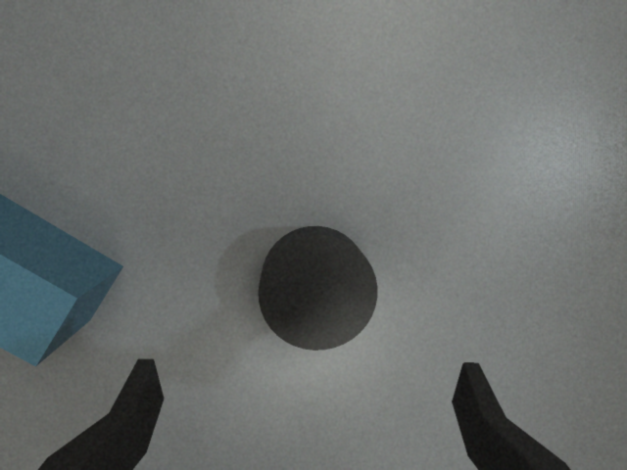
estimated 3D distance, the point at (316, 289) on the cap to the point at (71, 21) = 16 cm
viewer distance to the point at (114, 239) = 22 cm
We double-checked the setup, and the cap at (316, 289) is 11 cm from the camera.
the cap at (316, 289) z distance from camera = 11 cm
